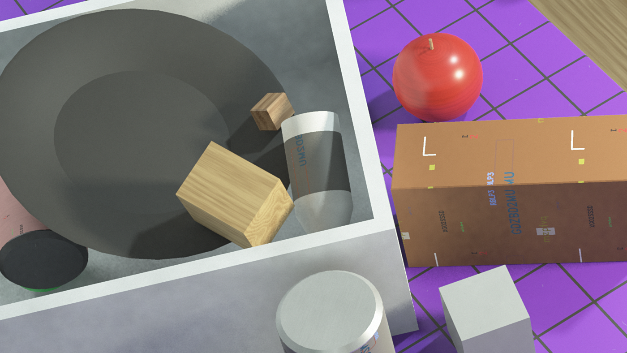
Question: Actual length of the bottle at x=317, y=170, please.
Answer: 0.09 meters

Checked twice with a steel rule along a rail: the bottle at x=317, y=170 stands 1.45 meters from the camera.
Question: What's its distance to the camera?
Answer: 1.45 meters

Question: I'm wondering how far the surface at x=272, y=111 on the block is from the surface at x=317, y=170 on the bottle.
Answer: 0.07 meters

